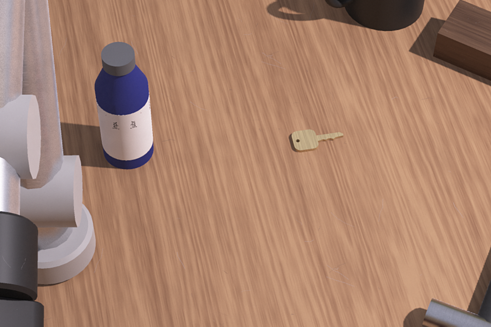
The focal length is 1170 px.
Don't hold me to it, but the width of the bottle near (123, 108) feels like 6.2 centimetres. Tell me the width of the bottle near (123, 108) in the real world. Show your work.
Distance ≈ 109.2 cm
Edges: (97, 109), (149, 102)
Apparent size = √((149 − 97)² + (109 − 102)²) = 52 px
Real size = distance × apparent size ÷ focal length = 109.2 × 52 ÷ 1170 = 4.9 cm
